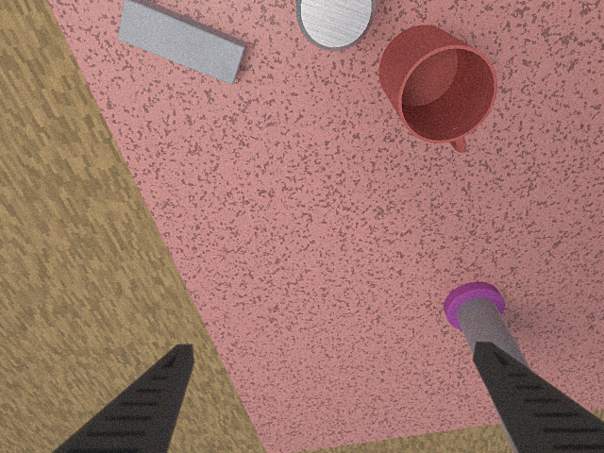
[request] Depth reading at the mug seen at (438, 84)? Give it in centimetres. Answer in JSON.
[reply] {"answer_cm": 51.1}
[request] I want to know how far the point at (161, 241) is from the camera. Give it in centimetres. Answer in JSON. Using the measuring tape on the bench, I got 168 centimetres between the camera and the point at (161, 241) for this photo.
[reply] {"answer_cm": 168}
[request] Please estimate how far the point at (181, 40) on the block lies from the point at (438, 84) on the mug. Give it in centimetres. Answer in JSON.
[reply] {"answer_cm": 29}
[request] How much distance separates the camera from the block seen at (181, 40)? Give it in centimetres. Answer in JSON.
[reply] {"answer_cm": 45.4}
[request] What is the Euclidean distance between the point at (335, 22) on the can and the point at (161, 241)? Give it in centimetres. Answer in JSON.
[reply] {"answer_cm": 144.9}
